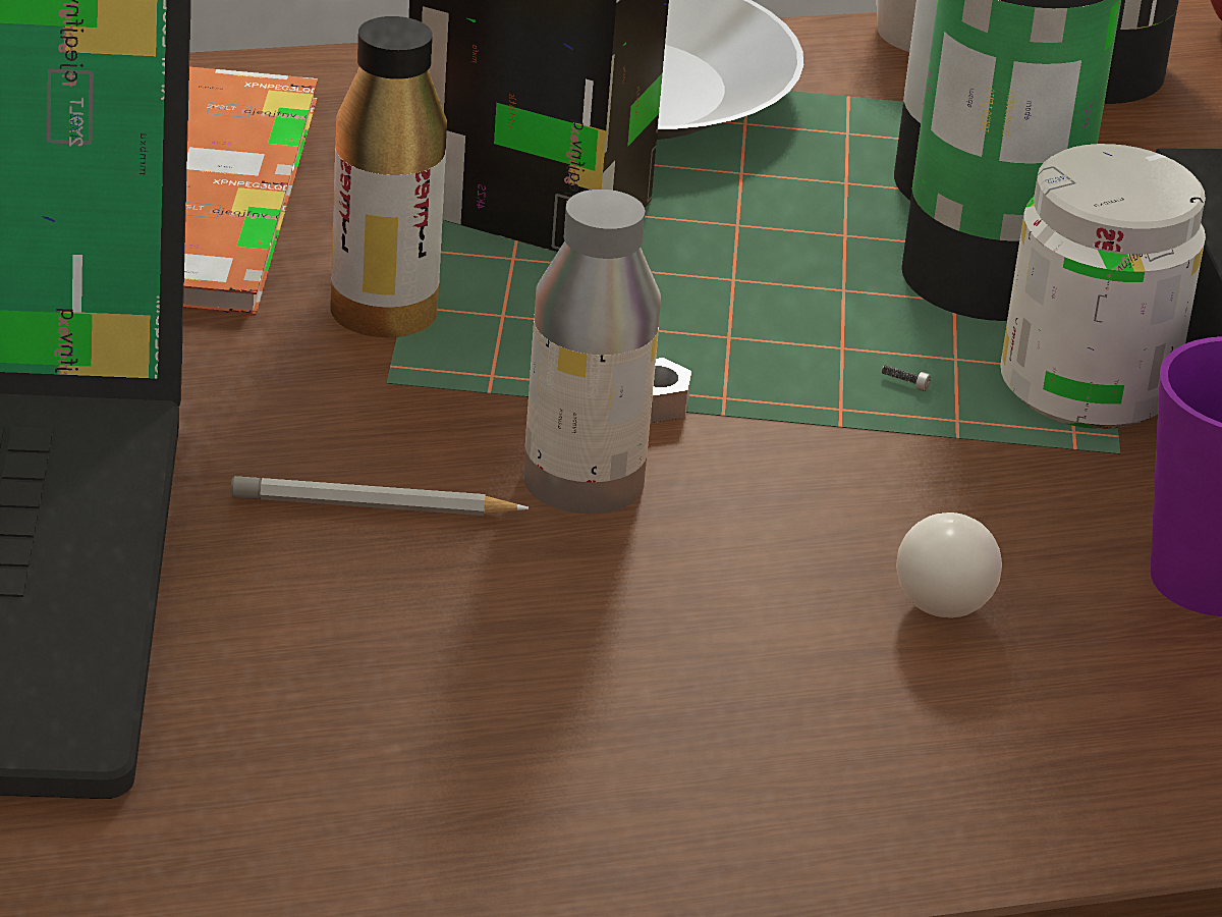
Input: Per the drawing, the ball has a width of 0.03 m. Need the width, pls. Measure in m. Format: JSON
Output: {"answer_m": 0.03}
